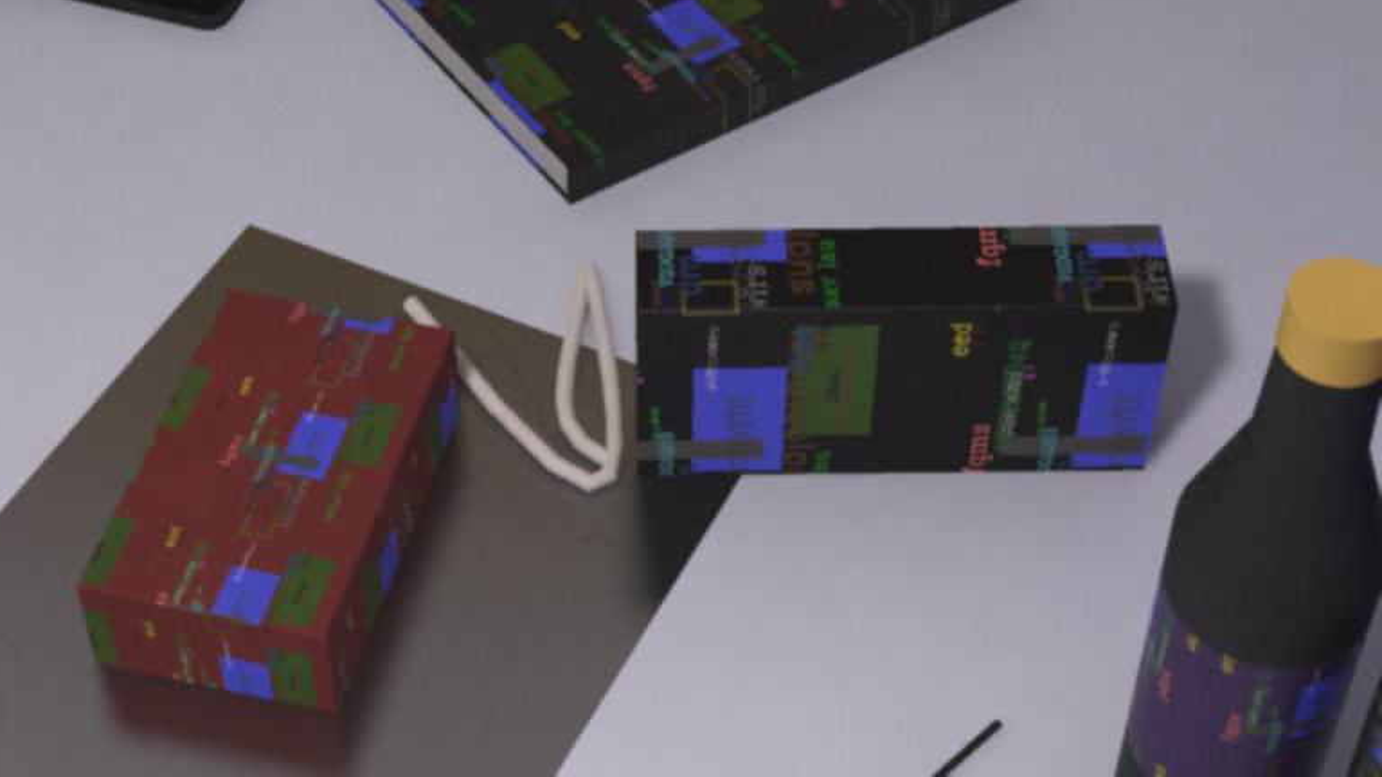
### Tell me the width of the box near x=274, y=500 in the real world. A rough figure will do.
9 cm.

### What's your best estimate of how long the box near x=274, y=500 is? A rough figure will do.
15 cm.

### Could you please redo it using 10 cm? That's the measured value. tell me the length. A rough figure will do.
10 cm.

